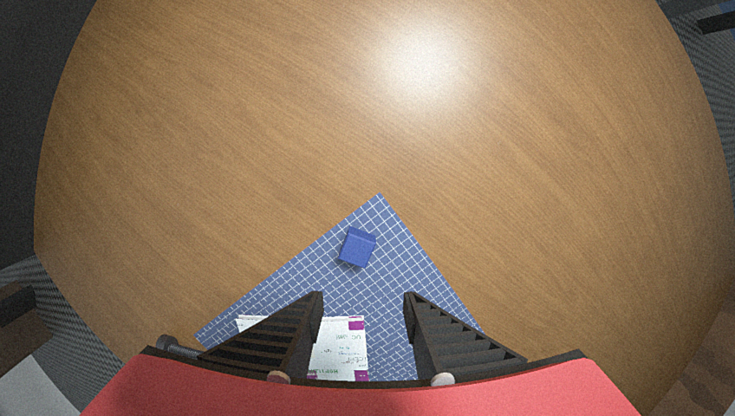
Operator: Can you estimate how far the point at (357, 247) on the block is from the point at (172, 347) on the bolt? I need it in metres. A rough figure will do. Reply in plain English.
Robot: Estimated: 0.3 metres.
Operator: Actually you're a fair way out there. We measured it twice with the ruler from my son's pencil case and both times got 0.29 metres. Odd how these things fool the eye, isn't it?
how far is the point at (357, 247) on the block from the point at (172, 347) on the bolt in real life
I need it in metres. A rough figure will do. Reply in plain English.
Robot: No need to estimate: it's 0.29 metres.
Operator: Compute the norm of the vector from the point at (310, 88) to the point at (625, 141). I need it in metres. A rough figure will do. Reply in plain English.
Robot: Straight line: 0.39 metres.
